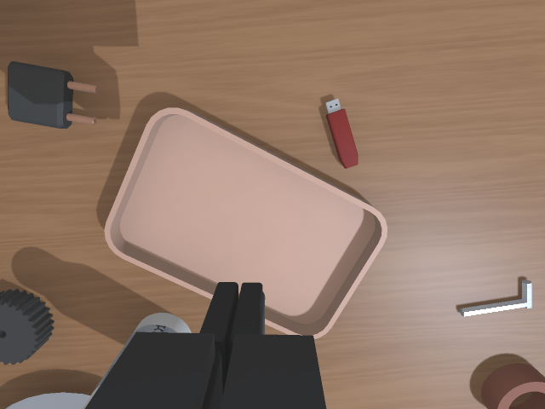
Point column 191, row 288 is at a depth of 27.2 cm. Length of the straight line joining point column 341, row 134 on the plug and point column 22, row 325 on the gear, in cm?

About 30.5 centimetres.

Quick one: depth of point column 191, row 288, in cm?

27.2 centimetres.

